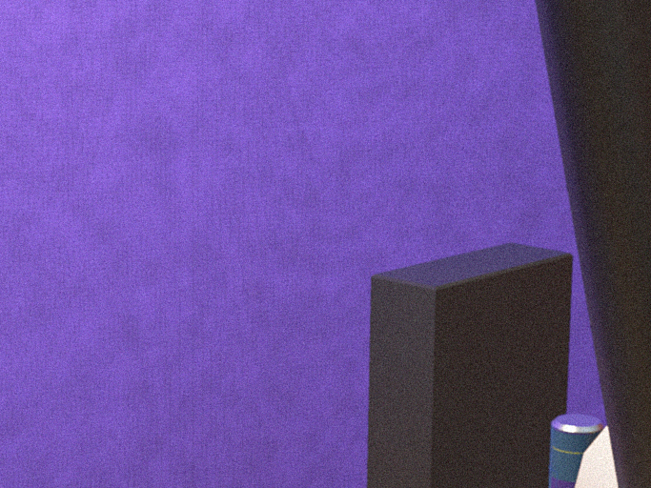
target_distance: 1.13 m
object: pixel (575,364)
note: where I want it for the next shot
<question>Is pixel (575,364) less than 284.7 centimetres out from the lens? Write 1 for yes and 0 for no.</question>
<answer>0</answer>
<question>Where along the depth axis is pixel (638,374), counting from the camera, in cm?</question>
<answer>72.3 centimetres</answer>
